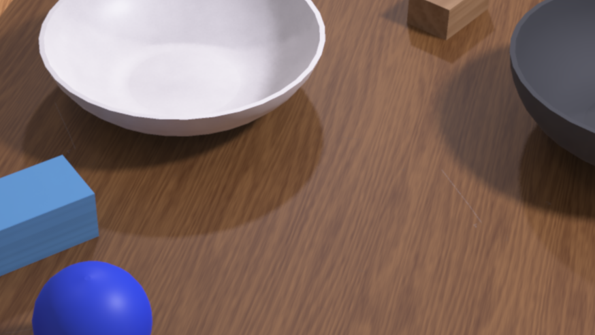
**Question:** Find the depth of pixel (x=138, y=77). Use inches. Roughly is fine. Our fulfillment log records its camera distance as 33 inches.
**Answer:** 33 inches.

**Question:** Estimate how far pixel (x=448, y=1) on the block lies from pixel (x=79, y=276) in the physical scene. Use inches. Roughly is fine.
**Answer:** It comes to 14 inches.

